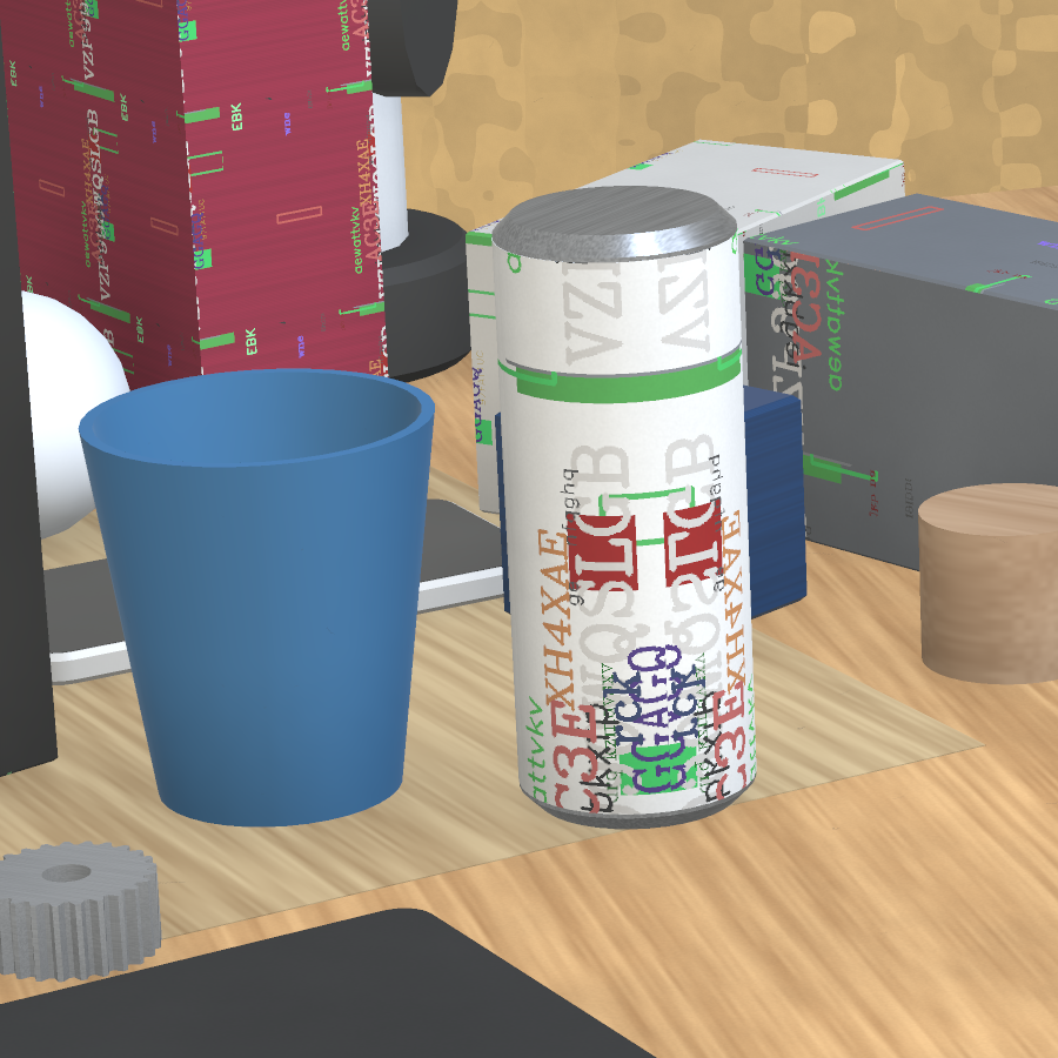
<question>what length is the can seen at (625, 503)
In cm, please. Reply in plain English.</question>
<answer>14 centimetres.</answer>
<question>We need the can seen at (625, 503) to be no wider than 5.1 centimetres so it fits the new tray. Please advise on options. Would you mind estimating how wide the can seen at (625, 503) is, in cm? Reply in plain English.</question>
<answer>About 5.2 centimetres across.</answer>
